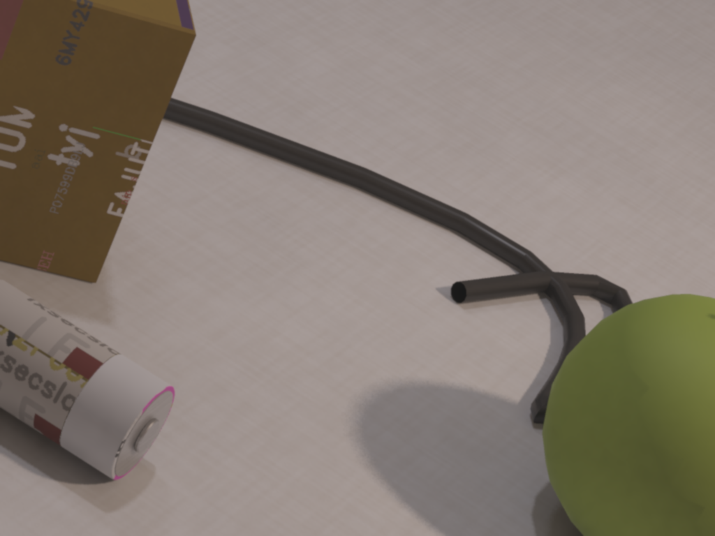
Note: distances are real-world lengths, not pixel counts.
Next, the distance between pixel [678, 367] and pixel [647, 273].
18.4 centimetres

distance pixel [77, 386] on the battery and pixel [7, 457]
2.4 centimetres

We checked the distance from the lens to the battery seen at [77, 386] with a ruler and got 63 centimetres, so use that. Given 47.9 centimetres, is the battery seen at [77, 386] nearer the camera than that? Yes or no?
no

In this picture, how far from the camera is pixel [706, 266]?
86.3 centimetres

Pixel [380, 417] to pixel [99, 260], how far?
8.4 centimetres

